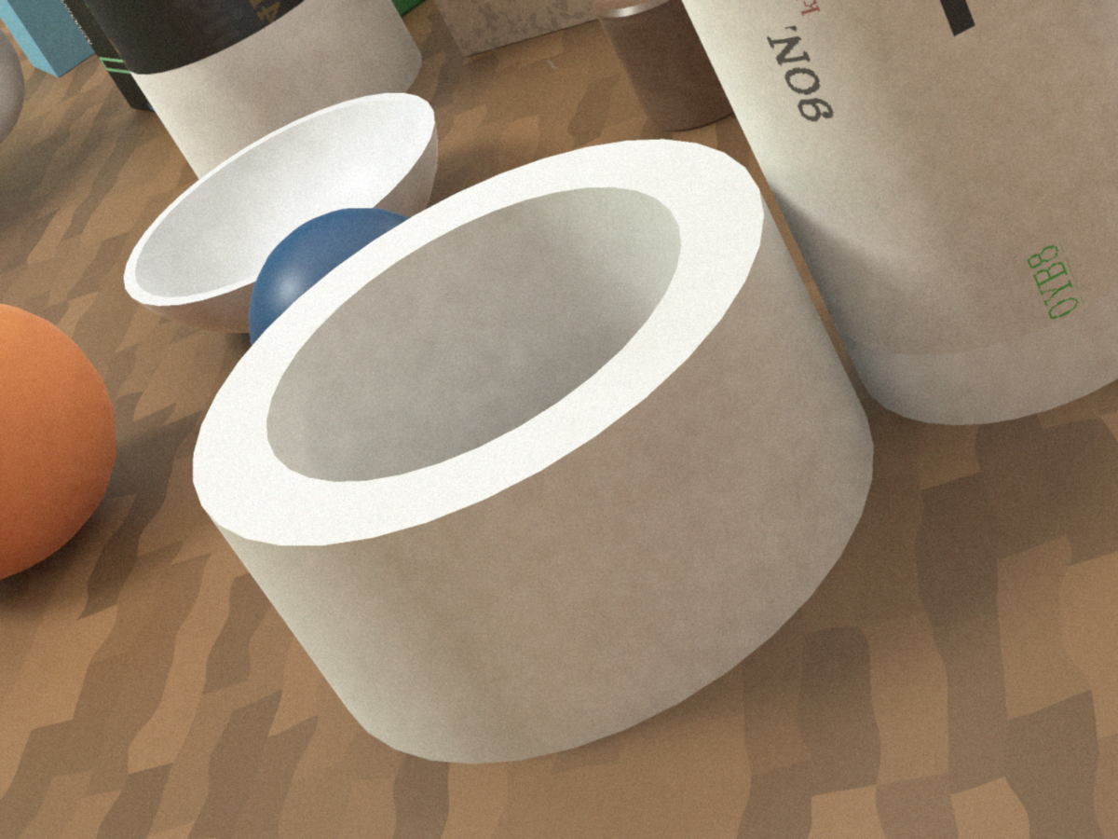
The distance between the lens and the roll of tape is 280 mm.
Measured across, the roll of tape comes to 99 mm.
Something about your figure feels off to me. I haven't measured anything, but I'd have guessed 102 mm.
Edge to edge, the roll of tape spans 99 mm.
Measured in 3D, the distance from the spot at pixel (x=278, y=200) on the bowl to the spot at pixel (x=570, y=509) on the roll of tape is 251 mm.
